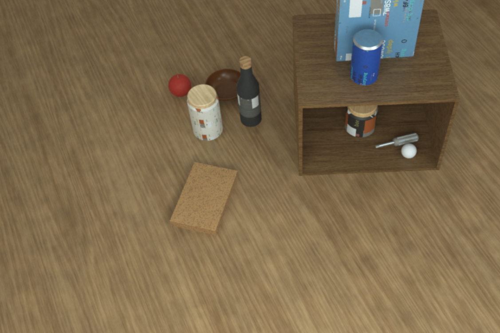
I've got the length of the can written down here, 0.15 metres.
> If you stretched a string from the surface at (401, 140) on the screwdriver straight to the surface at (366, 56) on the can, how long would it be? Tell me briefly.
Straight line: 0.42 metres.
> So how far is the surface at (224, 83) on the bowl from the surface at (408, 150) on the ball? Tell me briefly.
Straight line: 0.66 metres.
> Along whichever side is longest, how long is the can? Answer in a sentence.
You said it's 0.15 metres.
